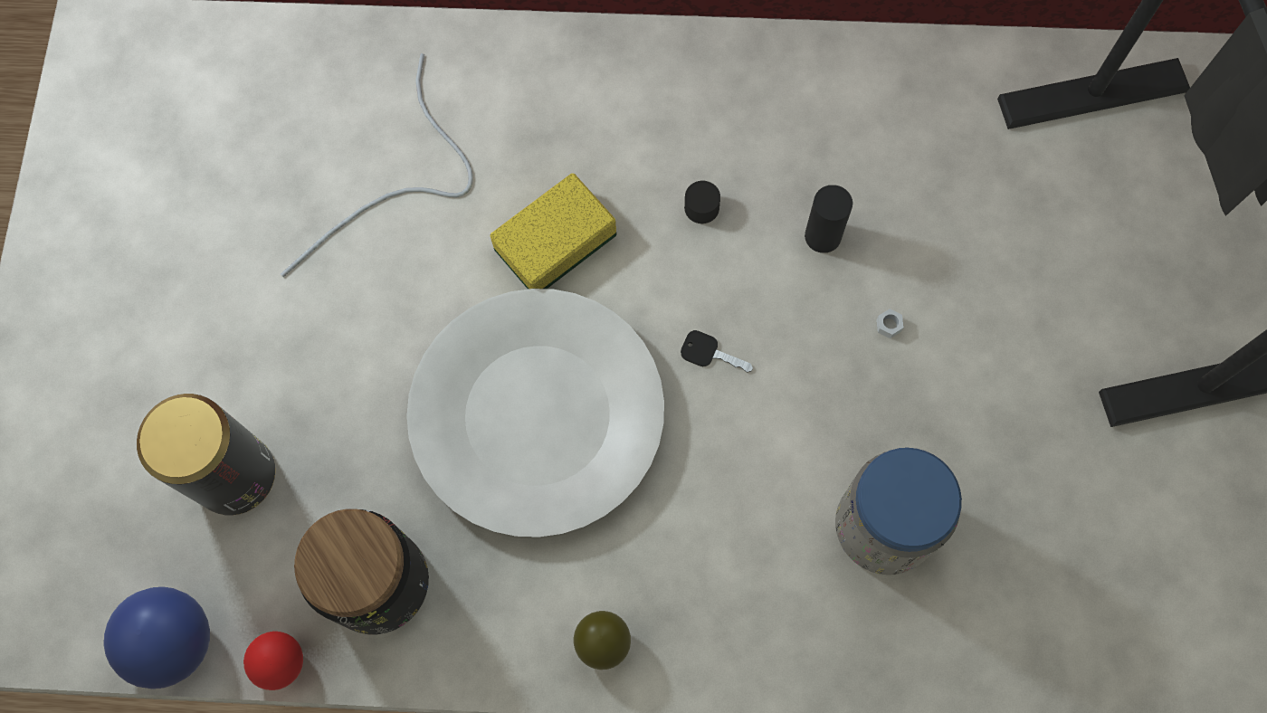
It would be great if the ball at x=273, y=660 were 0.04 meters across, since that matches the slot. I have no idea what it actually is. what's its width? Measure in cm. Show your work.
Depth ~ 93.8 cm
Endpoints: (243, 660), (302, 660)
Apparent size = 302 - 243 = 59 px
Focal length ~ 1280 px
Actual size = depth * apparent size / focal length = 93.8 * 59 / 1280 = 4.3 cm
